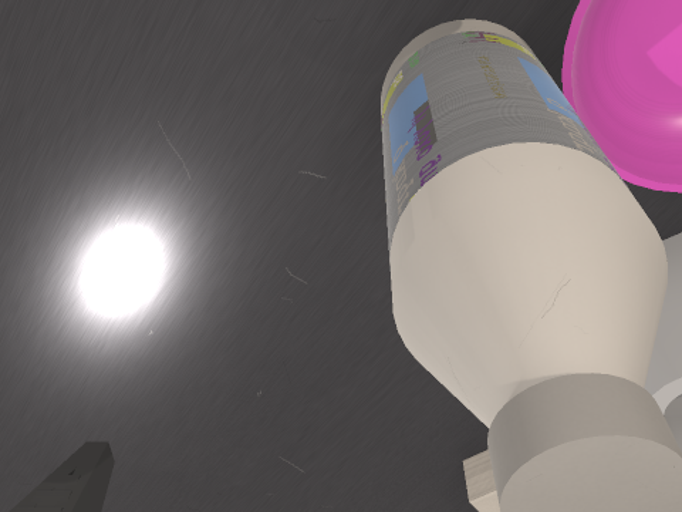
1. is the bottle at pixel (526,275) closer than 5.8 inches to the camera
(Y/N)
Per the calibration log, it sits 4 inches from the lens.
Y
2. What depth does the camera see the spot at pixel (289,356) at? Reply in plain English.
Along the camera's viewing axis, the spot at pixel (289,356) is 10.5 inches out.
